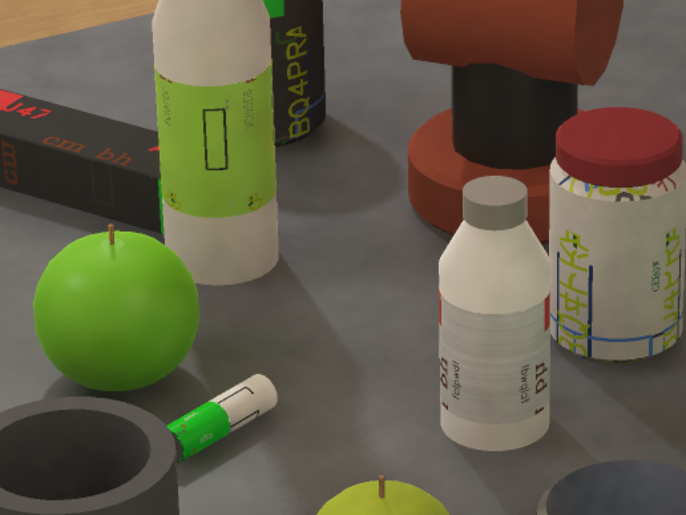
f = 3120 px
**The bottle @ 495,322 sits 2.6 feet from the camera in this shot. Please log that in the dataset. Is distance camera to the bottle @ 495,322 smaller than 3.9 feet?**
yes

